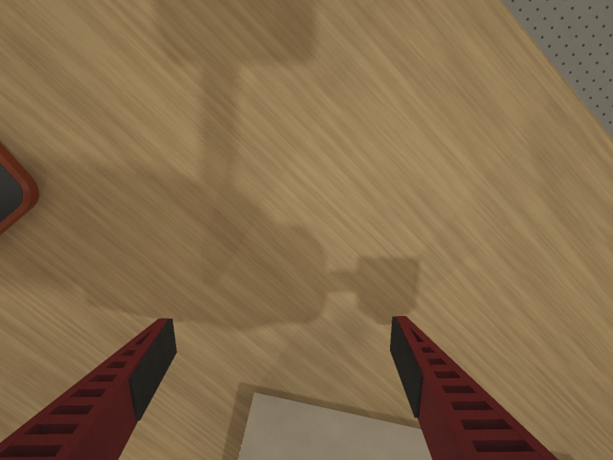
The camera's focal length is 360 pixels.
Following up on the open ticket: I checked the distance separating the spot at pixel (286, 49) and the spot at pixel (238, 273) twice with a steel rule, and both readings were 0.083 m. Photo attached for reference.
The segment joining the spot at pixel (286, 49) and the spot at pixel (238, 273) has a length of 0.083 m.
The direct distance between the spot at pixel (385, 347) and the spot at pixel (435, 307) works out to 0.027 m.
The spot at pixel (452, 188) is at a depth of 0.133 m.
